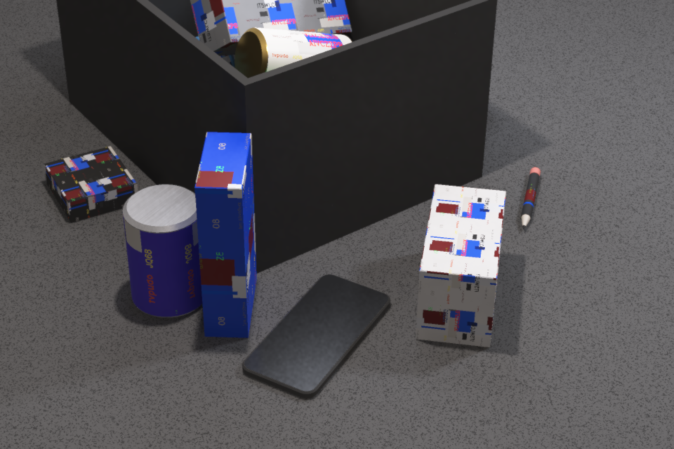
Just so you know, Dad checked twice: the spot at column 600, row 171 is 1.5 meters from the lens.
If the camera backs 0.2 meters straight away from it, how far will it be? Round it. 1.7 meters
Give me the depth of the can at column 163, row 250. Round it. 1.2 meters
